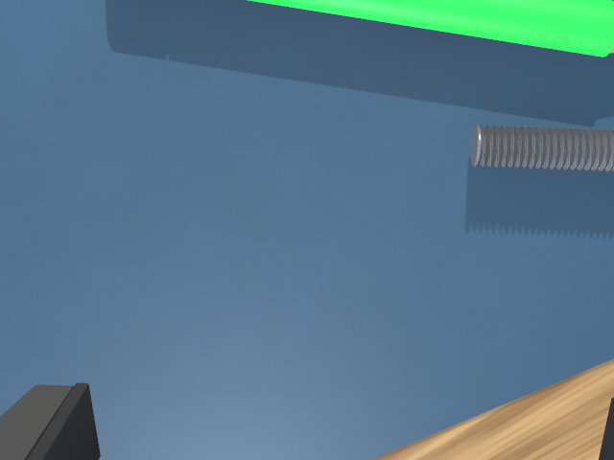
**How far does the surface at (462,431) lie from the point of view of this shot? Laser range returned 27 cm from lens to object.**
That's given as 27 cm.

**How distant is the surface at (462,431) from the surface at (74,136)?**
18.6 cm

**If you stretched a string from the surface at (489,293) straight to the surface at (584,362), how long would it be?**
I get 4.8 cm.

